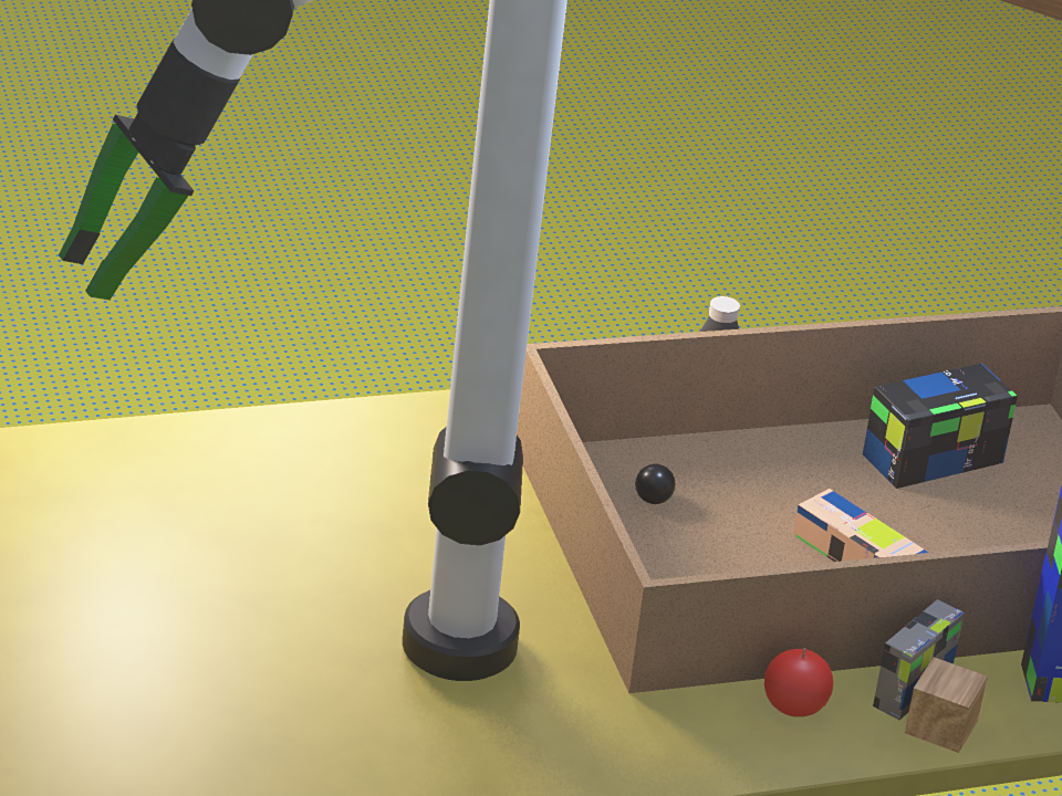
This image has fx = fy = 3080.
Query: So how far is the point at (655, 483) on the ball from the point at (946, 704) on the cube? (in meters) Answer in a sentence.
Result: From the point at (655, 483) on the ball to the point at (946, 704) on the cube it is 0.41m.
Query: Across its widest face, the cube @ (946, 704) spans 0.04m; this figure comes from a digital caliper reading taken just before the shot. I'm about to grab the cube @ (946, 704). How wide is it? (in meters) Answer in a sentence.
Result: The width across the cube @ (946, 704) works out to 0.04m.
